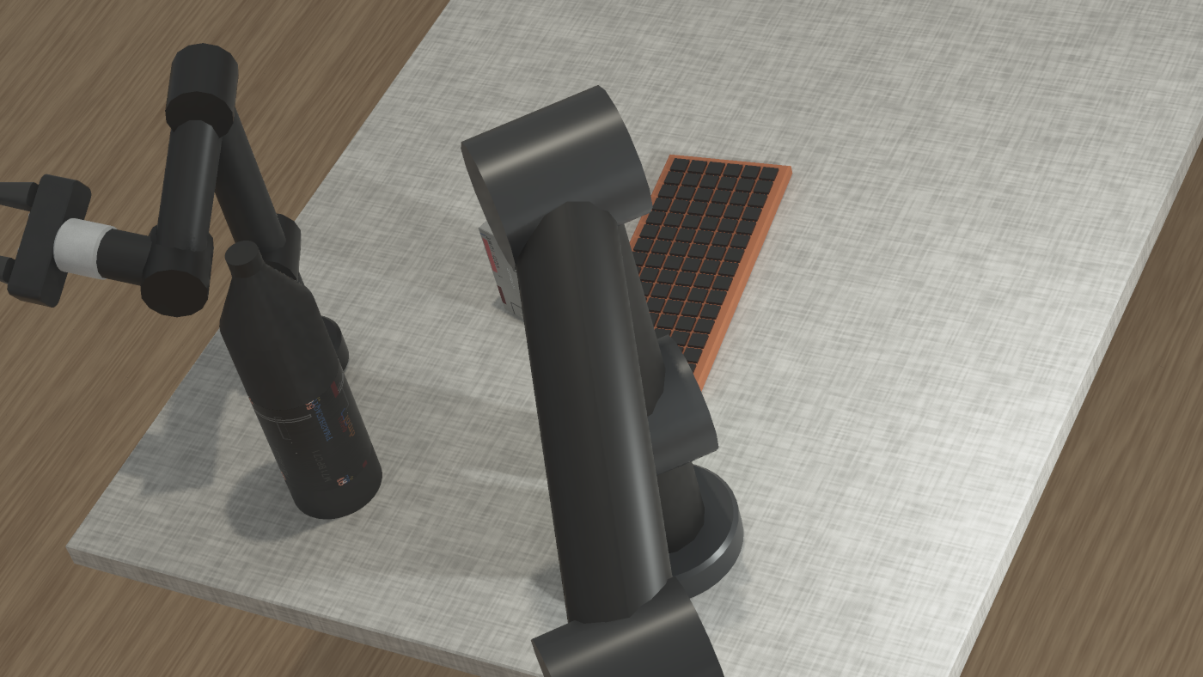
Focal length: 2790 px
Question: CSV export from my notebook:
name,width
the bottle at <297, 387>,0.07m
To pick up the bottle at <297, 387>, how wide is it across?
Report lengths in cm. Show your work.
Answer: Real span = 7.0 cm (your figure)
There's nothing to calculate: the width is 7.0 cm.
